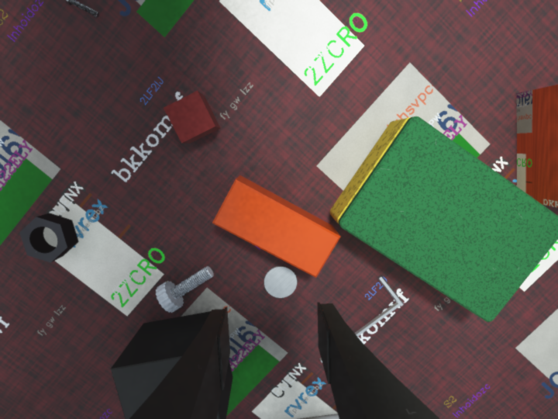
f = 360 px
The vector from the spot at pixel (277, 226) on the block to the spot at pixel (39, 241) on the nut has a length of 15.4 centimetres.
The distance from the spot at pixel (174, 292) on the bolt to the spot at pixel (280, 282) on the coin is 6.8 centimetres.
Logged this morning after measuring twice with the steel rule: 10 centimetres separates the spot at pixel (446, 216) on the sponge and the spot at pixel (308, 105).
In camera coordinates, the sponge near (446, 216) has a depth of 19 centimetres.
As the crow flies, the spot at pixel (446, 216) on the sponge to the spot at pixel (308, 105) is 10 centimetres.
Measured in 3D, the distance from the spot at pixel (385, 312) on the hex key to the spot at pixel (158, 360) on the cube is 14.2 centimetres.
